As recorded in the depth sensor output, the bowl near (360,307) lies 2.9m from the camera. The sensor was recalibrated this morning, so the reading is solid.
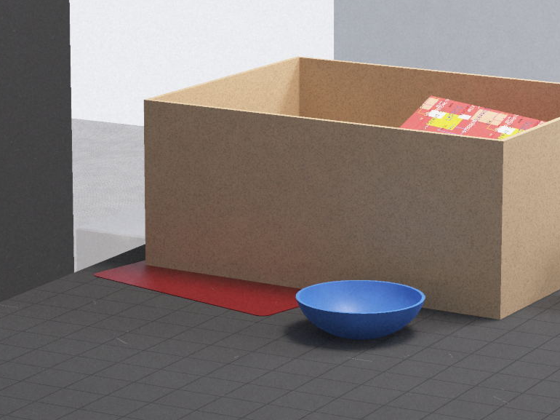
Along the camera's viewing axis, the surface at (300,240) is 3m out.
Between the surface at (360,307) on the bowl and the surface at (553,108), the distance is 0.5m.
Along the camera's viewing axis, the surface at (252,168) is 3m out.
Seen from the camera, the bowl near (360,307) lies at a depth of 2.9m.
